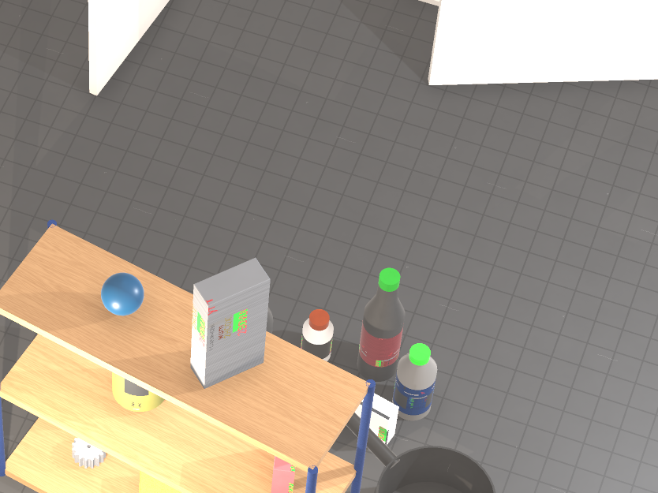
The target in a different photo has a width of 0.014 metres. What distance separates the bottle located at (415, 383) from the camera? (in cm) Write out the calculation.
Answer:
Physical span ≈ 5.7 cm
Endpoints: (395, 378), (434, 385)
Apparent span = √((434 − 395)² + (385 − 378)²) = 40 px
Focal length ≈ 2680 px
Depth = focal length × physical span / apparent span = 2680 × 5.7 / 40 = 381.9 cm
